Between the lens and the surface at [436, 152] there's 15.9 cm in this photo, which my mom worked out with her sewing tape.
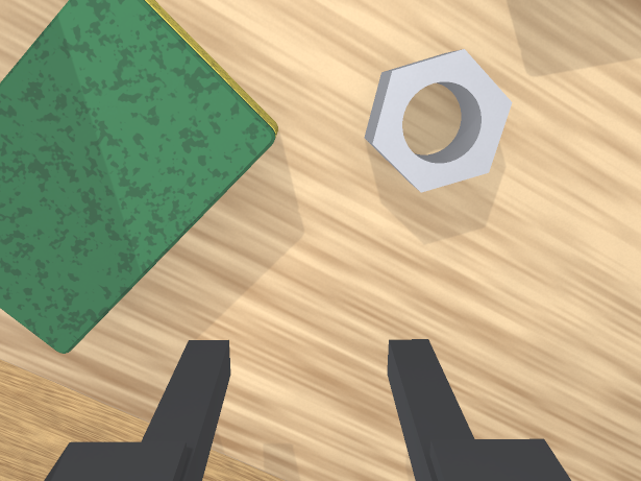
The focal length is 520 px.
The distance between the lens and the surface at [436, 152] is 15.9 cm.
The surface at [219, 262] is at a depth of 16.6 cm.
